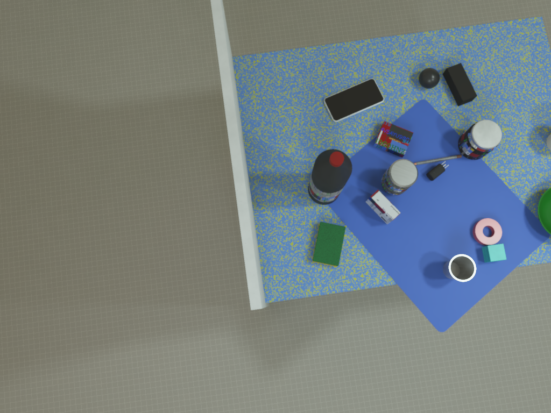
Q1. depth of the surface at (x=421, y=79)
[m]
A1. 1.5

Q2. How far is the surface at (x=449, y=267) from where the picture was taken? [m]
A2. 1.3

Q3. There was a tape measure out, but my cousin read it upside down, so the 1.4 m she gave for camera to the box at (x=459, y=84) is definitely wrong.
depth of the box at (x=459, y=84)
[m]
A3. 1.5

